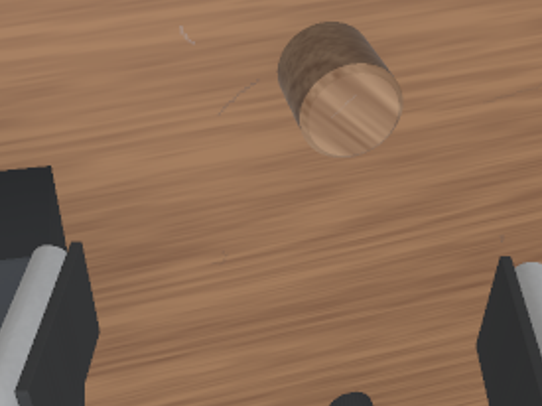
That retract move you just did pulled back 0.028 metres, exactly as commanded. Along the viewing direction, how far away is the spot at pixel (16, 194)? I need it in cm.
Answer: Around 16.1 cm
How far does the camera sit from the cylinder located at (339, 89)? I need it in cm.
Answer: Around 14.7 cm
